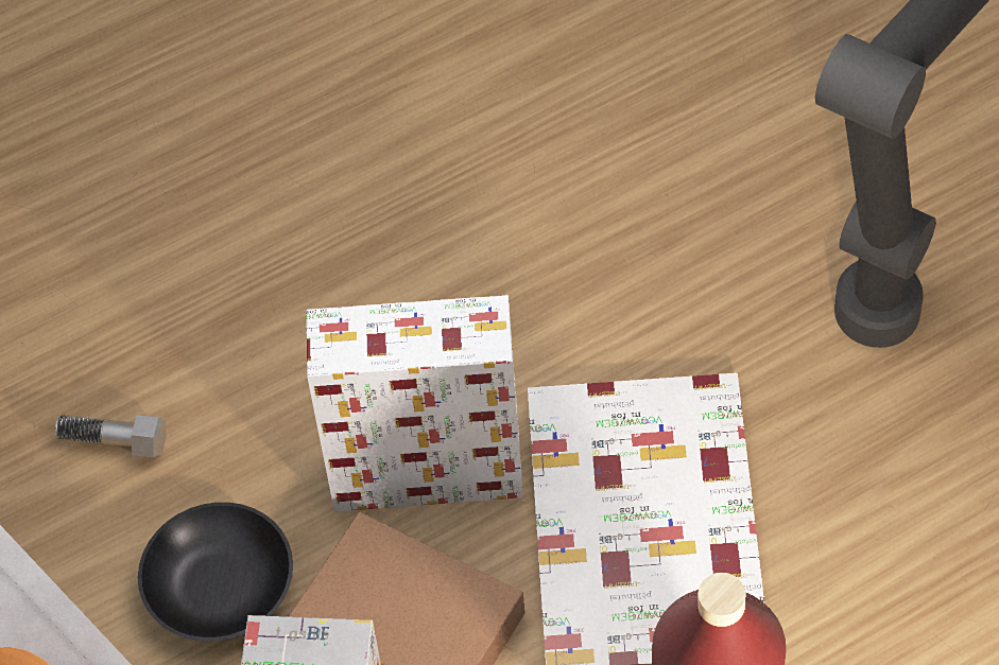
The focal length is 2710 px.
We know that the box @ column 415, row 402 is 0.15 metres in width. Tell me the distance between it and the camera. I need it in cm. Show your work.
Physical size ≈ 15.0 cm, as given
Edge pixels: (314, 411), (515, 395)
Apparent size = √((515 - 314)² + (411 - 395)²) = 202 px
Distance = focal length · physical size / apparent size = 2710 · 15.0 / 202 = 201.2 cm
